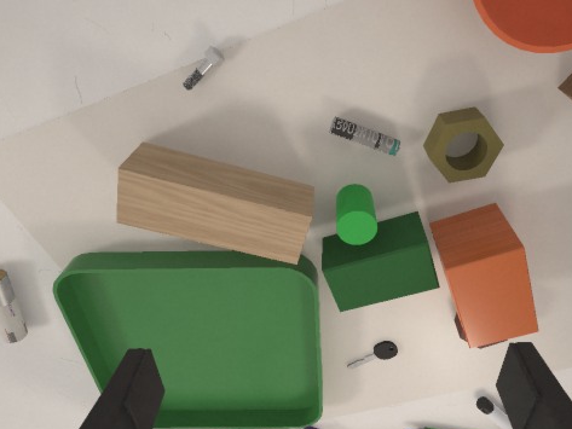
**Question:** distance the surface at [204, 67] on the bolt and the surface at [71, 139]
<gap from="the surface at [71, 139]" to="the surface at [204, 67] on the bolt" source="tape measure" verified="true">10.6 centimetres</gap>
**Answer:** Straight line: 10.6 centimetres.

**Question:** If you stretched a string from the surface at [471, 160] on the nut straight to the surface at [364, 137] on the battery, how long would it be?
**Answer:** It comes to 7 centimetres.

